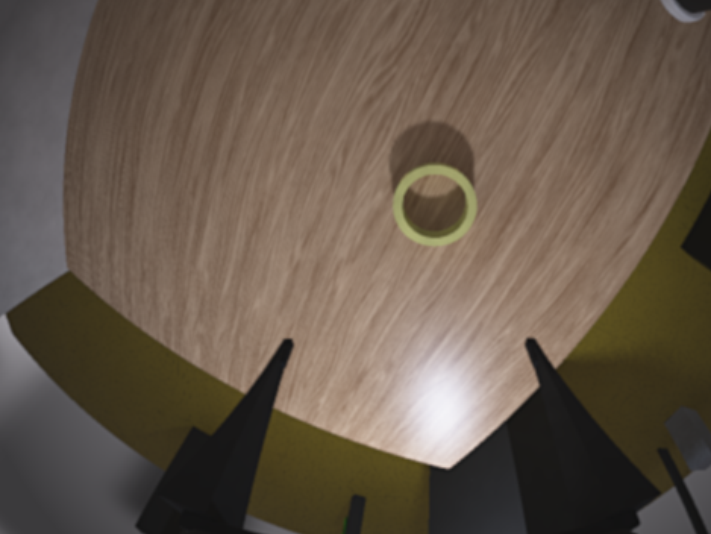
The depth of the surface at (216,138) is 403 mm.
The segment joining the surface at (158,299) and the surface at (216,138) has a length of 336 mm.
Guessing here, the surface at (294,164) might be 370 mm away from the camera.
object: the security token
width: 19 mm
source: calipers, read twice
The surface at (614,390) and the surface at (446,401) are 1748 mm apart.
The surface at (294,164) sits 397 mm from the camera.
